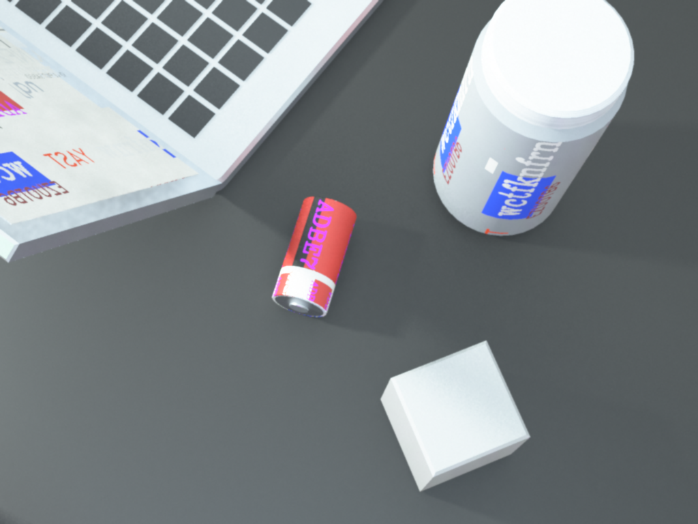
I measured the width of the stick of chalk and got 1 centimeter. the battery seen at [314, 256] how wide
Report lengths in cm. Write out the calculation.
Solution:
Depth ≈ 61.6 cm
Endpoints: (288, 247), (340, 264)
Apparent size = √((340 - 288)² + (264 - 247)²) = 55 px
Focal length ≈ 1340 px
Physical size = depth × apparent size / focal length = 61.6 × 55 / 1340 = 2.5 cm
